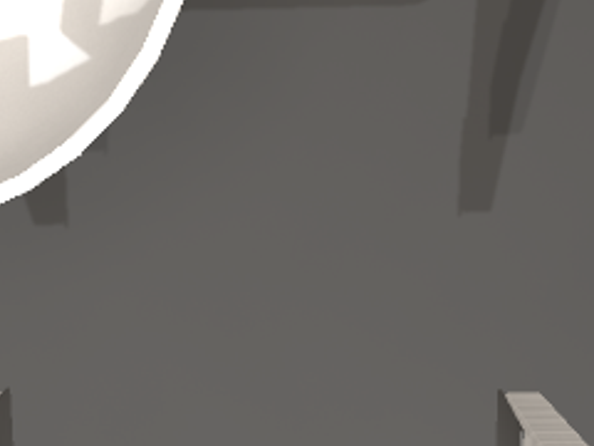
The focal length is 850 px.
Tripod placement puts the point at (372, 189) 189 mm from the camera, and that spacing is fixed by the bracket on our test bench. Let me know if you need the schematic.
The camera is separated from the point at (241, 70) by 183 mm.
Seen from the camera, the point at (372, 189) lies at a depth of 189 mm.
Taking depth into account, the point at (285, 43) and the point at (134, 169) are 43 mm apart.
